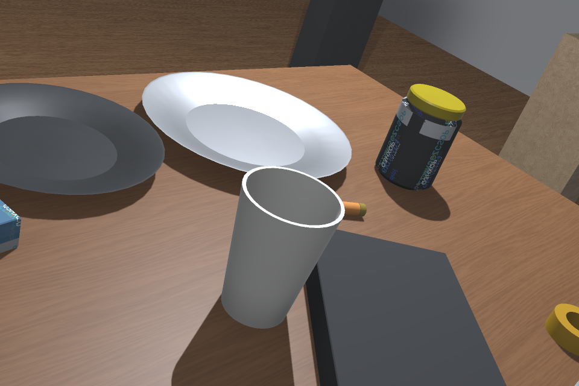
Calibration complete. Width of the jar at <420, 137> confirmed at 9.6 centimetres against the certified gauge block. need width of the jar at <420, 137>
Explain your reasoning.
Physical span ≈ 9.6 cm, as given
There's nothing to calculate: the width is 9.6 cm.
